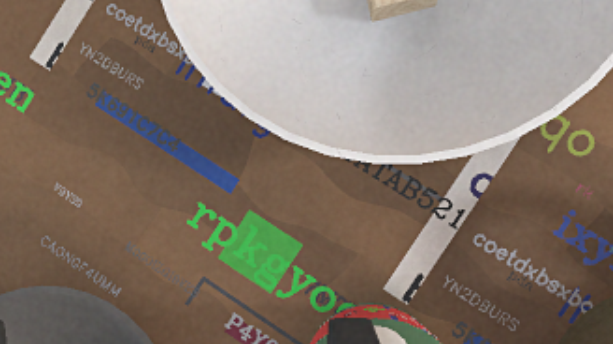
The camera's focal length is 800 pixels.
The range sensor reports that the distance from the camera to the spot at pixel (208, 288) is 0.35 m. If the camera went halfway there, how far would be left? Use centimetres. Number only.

17.5

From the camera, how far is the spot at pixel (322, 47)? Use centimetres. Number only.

35.3

